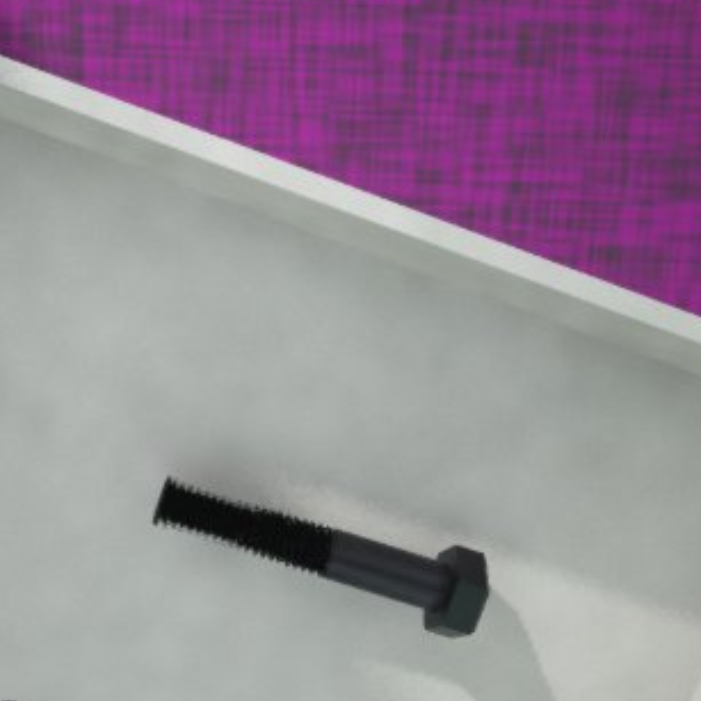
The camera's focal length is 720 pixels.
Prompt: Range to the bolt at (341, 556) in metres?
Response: 0.155m.

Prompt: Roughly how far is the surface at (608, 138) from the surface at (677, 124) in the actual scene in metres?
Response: 0.016m.

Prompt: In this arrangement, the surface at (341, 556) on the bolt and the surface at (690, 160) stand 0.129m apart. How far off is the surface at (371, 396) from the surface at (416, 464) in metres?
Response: 0.021m.

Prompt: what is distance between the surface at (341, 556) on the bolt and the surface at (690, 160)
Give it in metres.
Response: 0.129m.

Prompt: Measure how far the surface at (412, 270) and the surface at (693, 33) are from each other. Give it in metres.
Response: 0.087m.

